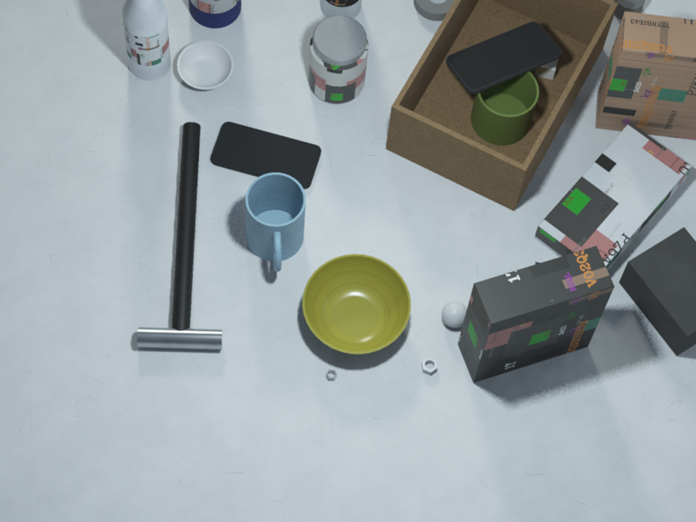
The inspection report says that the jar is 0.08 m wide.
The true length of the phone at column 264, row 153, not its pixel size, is 0.14 m.
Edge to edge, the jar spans 0.08 m.
